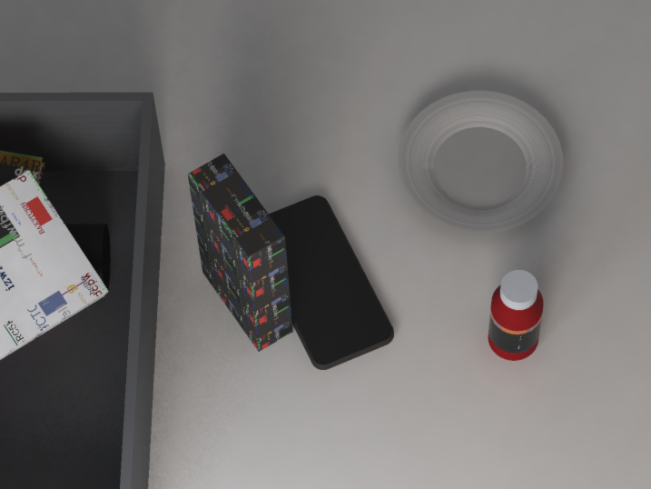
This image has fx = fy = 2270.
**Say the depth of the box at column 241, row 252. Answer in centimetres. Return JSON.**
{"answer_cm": 179}

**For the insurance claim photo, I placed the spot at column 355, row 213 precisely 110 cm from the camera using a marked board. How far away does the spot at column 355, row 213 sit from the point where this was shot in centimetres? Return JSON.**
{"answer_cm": 110}

